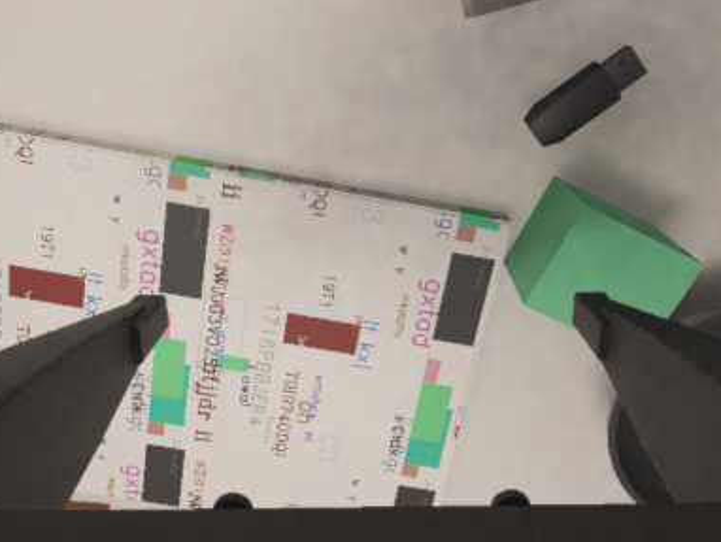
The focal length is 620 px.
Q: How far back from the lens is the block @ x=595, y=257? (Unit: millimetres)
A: 202
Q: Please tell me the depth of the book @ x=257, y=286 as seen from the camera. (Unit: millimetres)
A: 244
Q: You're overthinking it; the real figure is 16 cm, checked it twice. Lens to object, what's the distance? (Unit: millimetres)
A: 160
